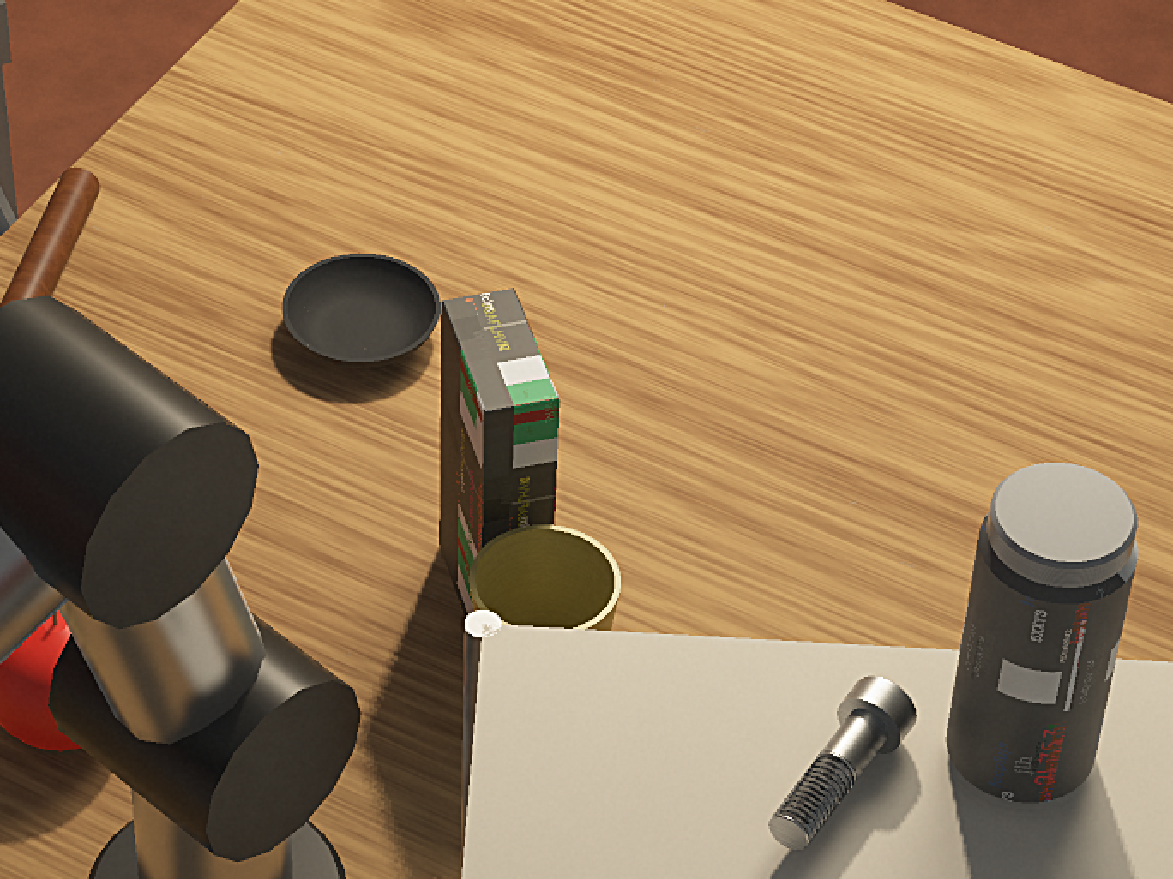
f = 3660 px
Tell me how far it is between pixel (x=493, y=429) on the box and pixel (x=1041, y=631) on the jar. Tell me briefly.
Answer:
From pixel (x=493, y=429) on the box to pixel (x=1041, y=631) on the jar it is 1.4 ft.
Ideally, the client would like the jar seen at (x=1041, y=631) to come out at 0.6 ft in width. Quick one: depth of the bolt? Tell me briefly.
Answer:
The bolt sits 5.1 ft from the camera.
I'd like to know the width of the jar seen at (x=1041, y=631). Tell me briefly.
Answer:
The jar seen at (x=1041, y=631) has a width of 0.2 ft.
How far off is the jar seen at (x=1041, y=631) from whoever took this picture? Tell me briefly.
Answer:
Measured from the camera, the jar seen at (x=1041, y=631) is 4.9 ft away.
